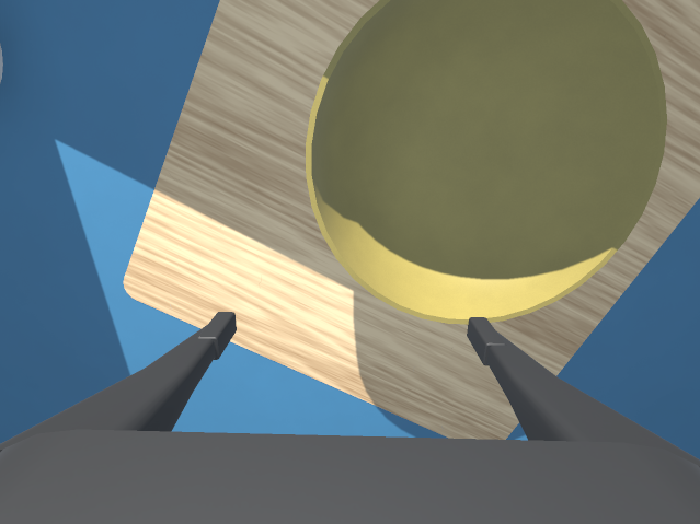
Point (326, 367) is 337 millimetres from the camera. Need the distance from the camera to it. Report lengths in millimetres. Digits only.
337
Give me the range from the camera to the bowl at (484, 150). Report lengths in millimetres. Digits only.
274
